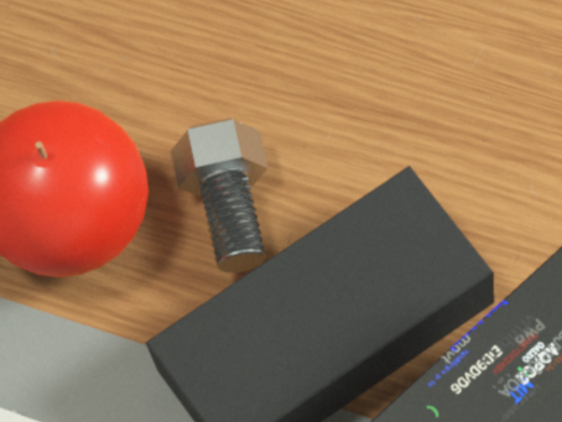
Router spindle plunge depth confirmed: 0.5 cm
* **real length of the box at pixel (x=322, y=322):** 12.3 cm
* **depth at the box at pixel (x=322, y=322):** 90.9 cm
